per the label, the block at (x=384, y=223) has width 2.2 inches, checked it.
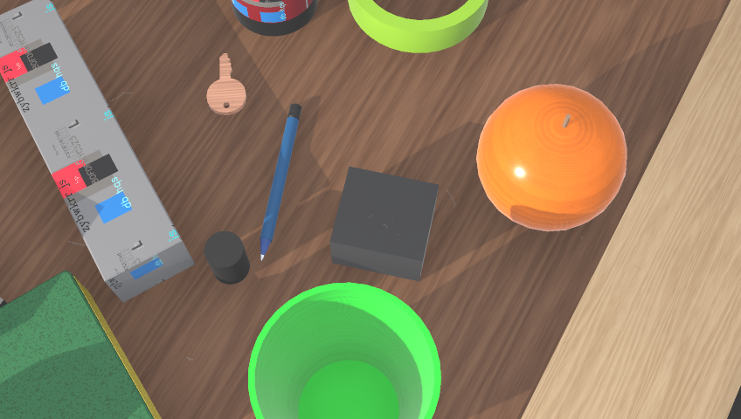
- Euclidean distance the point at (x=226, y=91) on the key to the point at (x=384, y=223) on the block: 6.1 inches
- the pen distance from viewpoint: 22.5 inches
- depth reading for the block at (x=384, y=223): 20.7 inches
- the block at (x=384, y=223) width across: 2.2 inches
